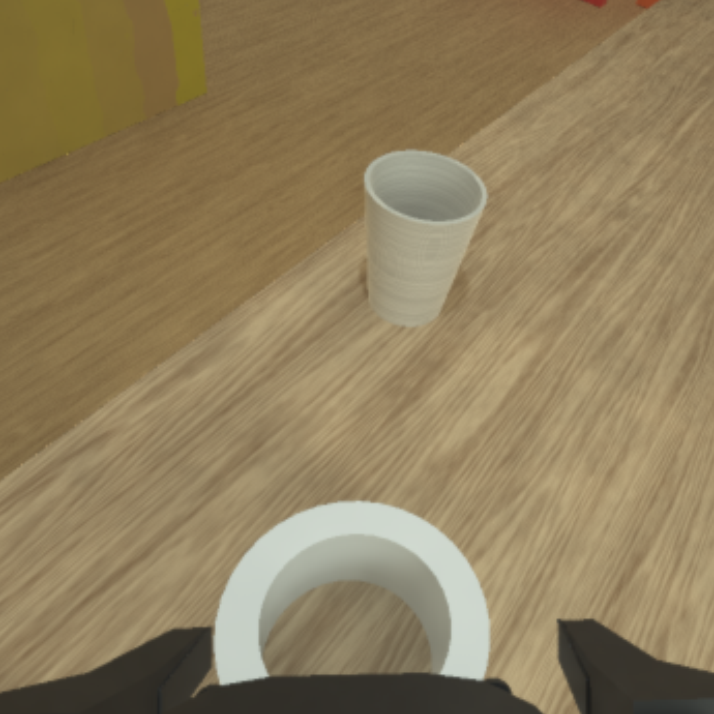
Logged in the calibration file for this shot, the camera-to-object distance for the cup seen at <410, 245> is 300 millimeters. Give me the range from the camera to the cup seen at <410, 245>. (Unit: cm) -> 30 centimeters.
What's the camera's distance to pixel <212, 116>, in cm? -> Around 145.8 centimeters.
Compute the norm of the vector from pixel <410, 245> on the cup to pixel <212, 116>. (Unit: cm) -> Around 127.8 centimeters.
